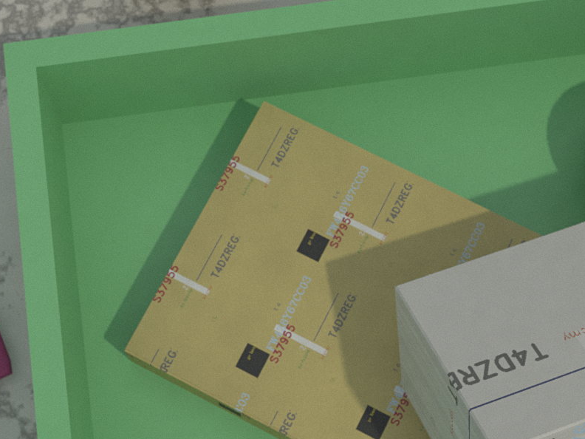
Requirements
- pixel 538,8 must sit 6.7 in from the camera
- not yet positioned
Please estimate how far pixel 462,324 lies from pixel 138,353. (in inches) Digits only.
6.1
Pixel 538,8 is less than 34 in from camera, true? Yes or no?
yes
